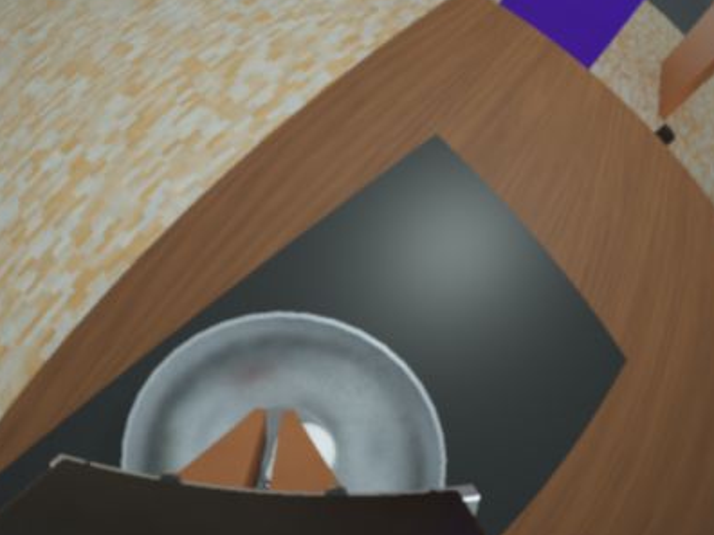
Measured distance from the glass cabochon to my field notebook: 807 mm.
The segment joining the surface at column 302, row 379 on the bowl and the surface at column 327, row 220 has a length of 132 mm.
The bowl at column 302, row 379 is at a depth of 271 mm.
